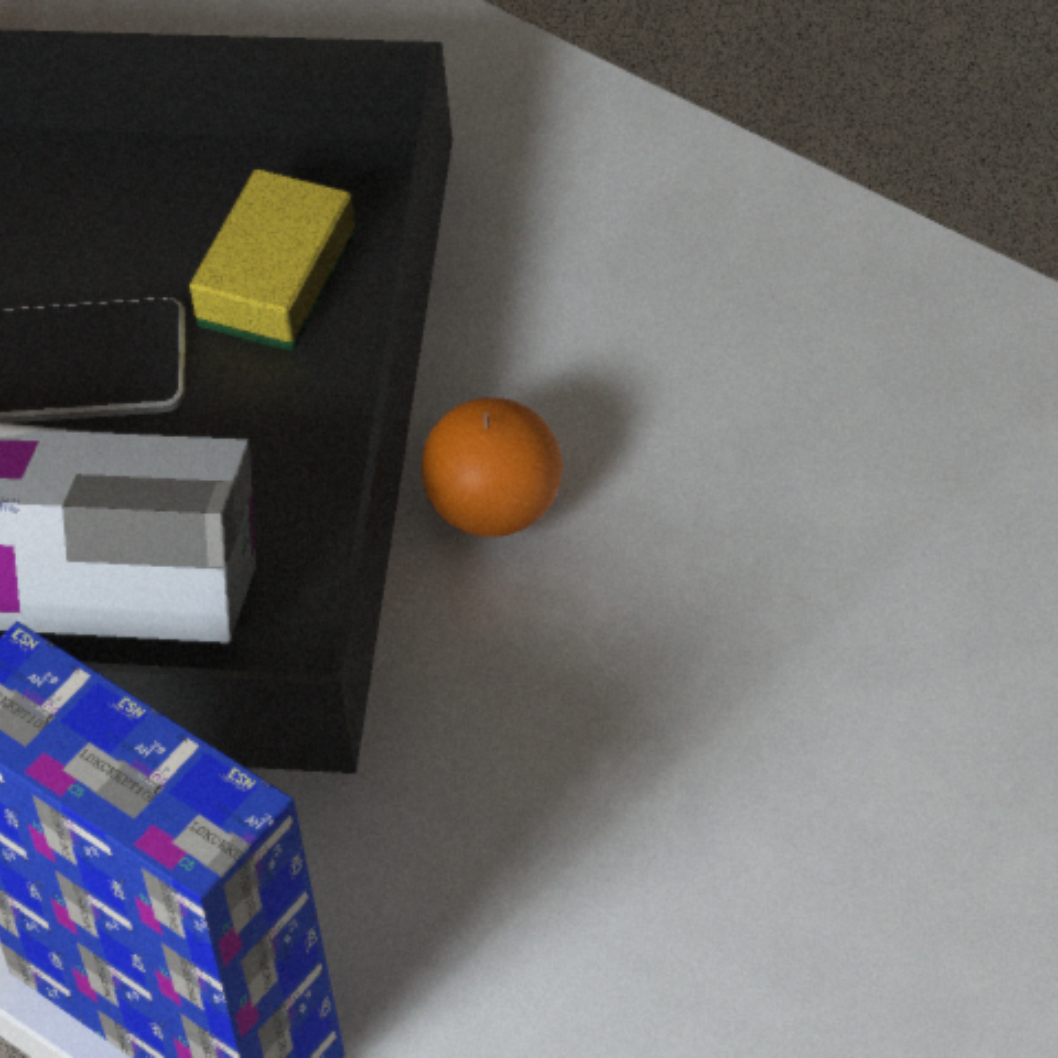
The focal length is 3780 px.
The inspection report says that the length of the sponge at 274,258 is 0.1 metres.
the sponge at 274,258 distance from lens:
2.13 metres
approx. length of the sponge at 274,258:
0.1 metres
